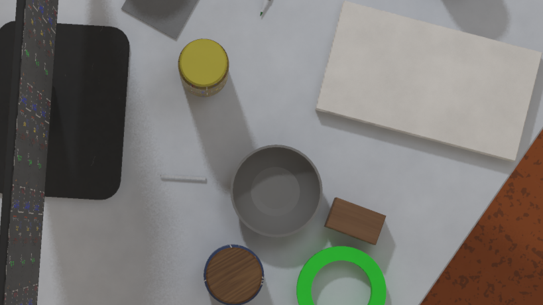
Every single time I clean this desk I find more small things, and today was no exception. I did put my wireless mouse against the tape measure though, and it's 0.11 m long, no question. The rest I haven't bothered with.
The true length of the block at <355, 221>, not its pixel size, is 0.07 m.
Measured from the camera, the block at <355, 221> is 2.24 m away.
